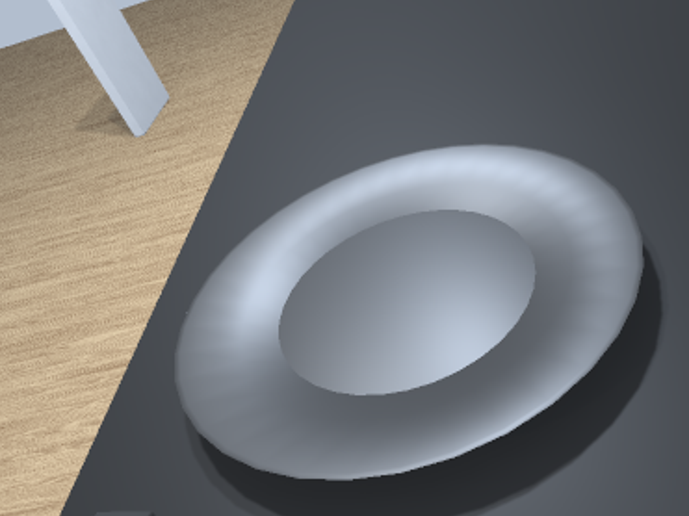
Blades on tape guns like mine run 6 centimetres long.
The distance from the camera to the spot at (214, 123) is 252 centimetres.
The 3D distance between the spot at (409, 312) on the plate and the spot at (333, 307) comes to 5 centimetres.
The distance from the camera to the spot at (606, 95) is 46 centimetres.
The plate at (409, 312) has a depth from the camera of 35 centimetres.
